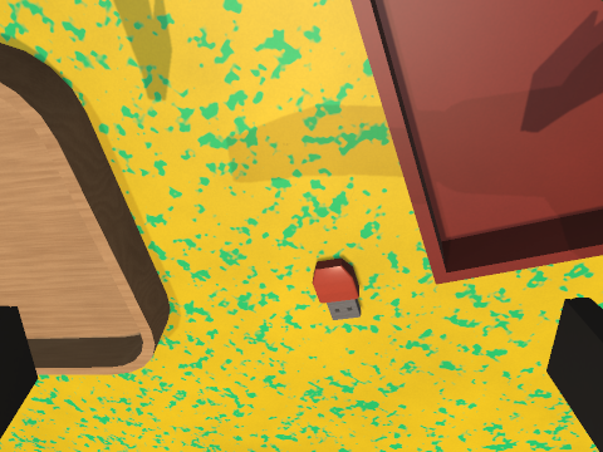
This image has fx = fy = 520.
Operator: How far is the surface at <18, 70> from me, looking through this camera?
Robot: Approximately 159 mm.
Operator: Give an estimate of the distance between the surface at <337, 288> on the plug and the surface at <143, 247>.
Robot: Approximately 81 mm.
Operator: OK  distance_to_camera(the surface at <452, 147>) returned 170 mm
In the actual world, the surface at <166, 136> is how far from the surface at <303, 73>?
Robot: Approximately 55 mm.
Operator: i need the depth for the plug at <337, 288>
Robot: Approximately 208 mm.
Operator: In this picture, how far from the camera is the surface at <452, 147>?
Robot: 170 mm.
